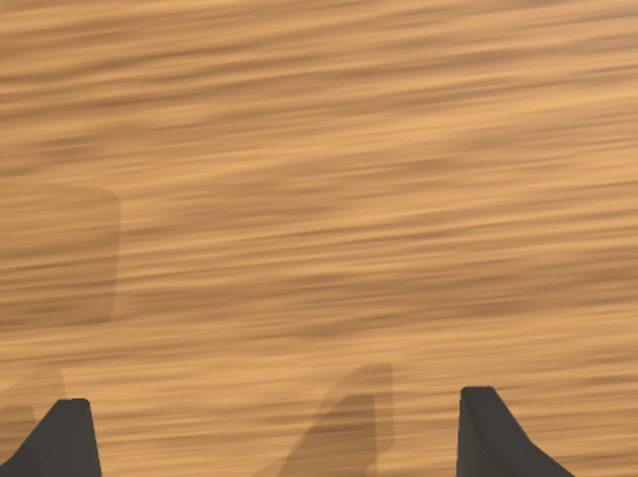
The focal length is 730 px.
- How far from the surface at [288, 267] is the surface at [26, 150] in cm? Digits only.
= 5.7
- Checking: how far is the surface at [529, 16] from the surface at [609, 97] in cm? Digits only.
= 2.1
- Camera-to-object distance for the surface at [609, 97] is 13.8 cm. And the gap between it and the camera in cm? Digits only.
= 13.8
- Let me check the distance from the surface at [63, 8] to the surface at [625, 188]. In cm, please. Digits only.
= 11.2
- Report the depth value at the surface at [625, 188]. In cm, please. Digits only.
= 14.2
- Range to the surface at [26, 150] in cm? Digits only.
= 14.4
